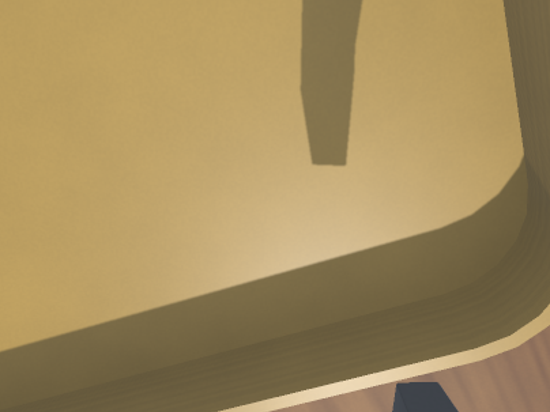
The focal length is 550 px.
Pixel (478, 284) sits 14 cm from the camera.
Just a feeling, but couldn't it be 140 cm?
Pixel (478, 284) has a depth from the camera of 14 cm.
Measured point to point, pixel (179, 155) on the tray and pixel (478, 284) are 8 cm apart.
